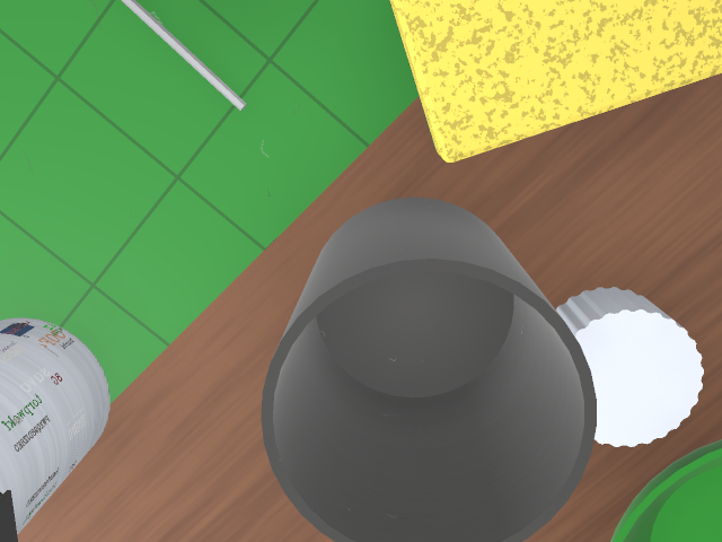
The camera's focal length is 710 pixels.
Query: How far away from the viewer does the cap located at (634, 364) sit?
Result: I'd say 0.253 m.
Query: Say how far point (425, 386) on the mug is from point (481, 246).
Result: They're about 0.105 m apart.
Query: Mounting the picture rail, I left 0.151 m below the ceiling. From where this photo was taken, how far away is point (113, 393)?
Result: About 0.298 m.
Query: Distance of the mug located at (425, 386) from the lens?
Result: Roughly 0.286 m from the viewpoint.
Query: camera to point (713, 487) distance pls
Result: The depth is 0.292 m.
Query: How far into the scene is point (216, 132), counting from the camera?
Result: 0.27 m.
